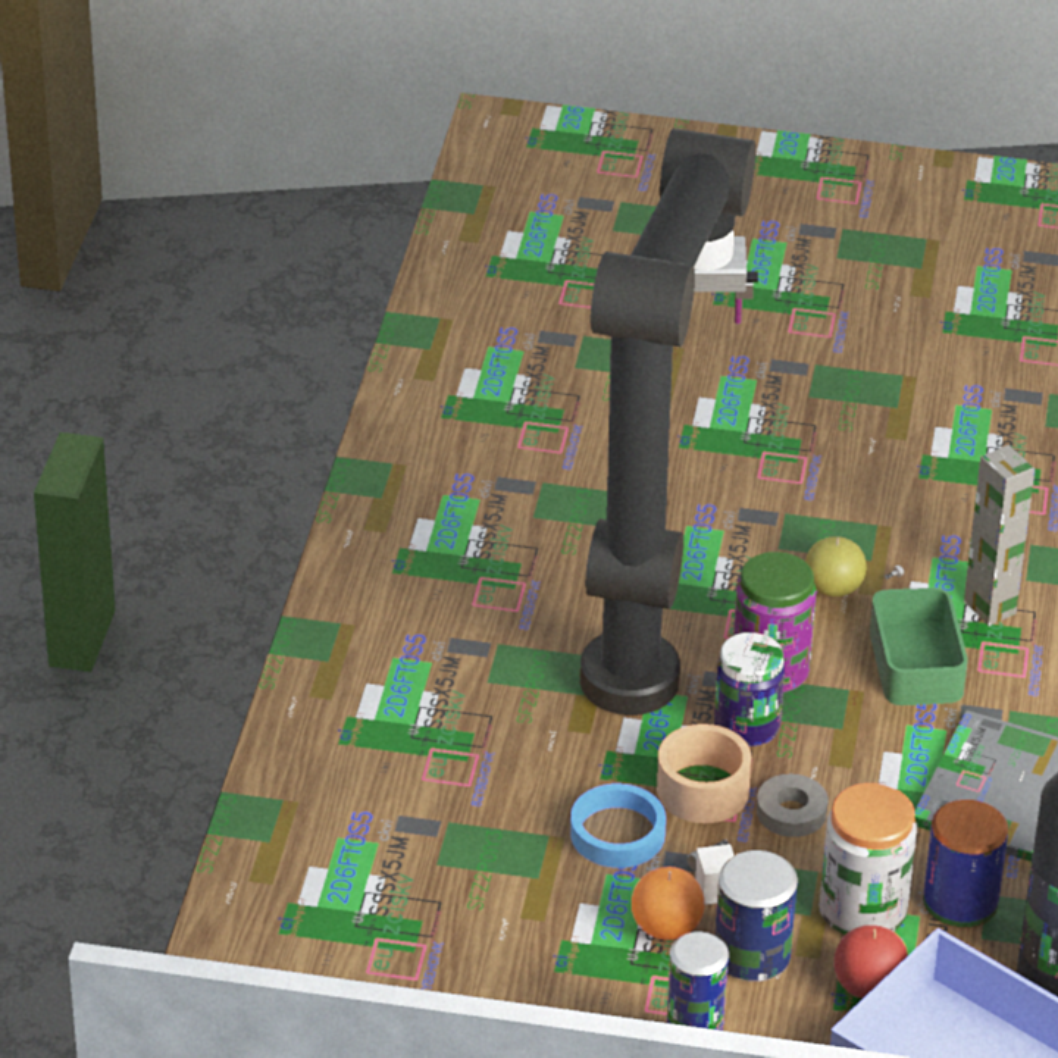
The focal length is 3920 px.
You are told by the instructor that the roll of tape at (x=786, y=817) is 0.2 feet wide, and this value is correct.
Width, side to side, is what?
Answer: 0.2 feet
